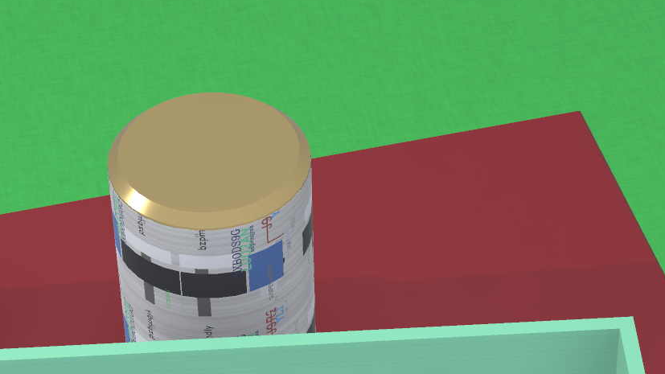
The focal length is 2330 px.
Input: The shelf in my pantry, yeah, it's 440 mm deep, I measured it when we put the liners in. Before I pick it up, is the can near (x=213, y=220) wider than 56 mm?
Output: Yes
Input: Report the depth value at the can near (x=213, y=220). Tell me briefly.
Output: Its depth is about 820 mm.
